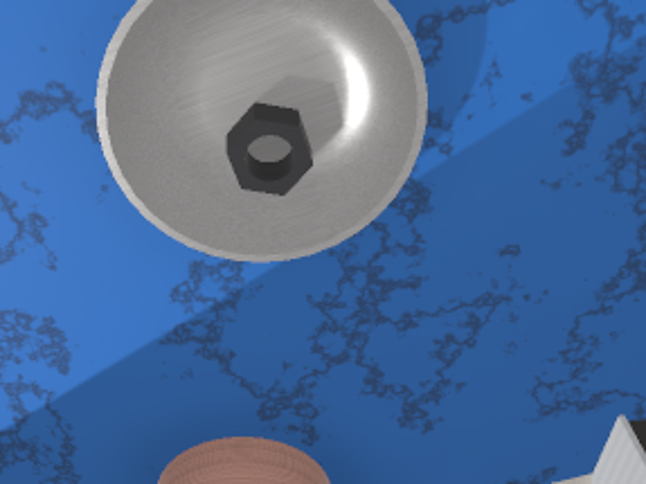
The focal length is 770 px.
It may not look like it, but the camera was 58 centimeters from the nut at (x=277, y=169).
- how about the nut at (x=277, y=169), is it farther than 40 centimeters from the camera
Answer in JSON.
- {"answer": true}
